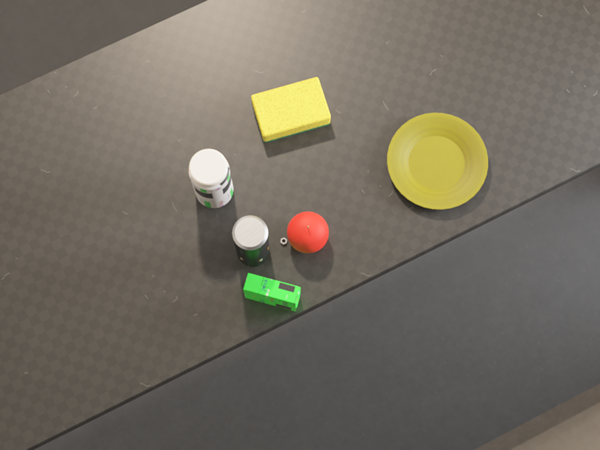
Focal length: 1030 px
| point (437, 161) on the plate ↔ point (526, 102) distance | 0.6 feet |
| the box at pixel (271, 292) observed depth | 5.1 feet |
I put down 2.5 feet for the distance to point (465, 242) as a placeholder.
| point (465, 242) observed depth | 8.6 feet |
